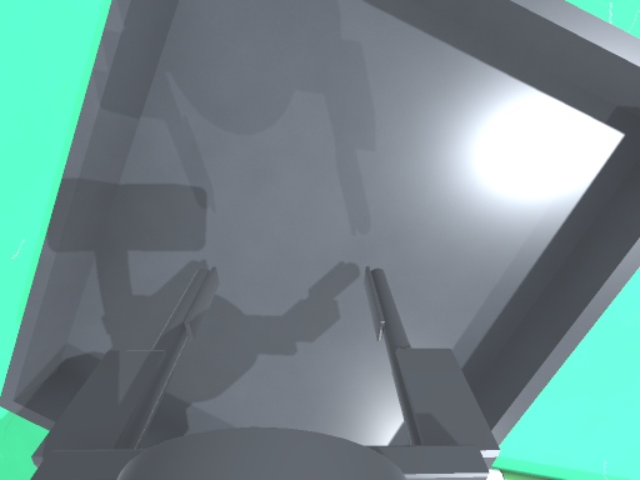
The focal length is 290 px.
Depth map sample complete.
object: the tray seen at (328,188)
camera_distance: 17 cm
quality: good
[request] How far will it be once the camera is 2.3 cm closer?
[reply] 14.7 cm
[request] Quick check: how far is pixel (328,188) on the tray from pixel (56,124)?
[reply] 17.3 cm
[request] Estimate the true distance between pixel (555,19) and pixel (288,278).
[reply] 17.5 cm
